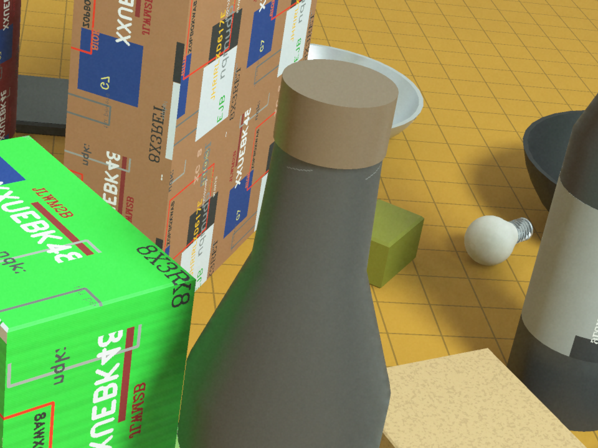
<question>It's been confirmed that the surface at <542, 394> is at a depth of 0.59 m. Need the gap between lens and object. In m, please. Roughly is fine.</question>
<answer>0.59</answer>
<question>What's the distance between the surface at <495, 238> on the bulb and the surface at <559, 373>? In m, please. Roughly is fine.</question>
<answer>0.14</answer>
